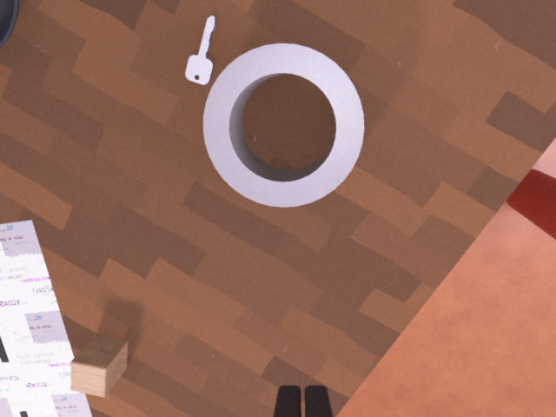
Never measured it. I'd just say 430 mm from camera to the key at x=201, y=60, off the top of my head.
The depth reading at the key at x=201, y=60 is 362 mm.
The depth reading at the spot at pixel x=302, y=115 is 367 mm.
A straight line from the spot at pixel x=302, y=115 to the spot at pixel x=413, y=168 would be 98 mm long.
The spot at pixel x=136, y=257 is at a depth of 419 mm.
